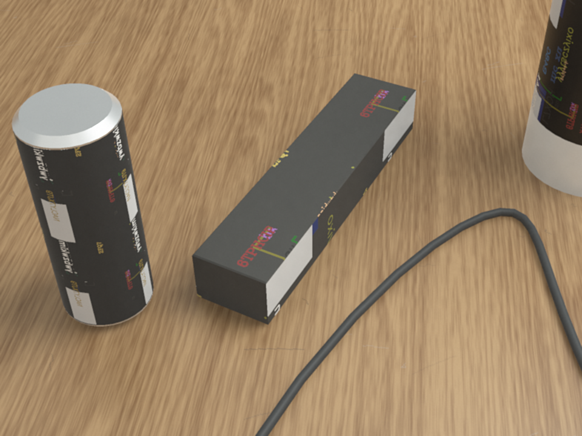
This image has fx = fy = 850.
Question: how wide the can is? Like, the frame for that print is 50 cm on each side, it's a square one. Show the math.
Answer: Distance ≈ 44.1 cm
Edges: (38, 218), (136, 190)
Size in pixels = sqrt((136 - 38)^2 + (218 - 190)^2) = 102 px
Actual size = distance * size in pixels / focal length = 44.1 * 102 / 850 = 5.3 cm
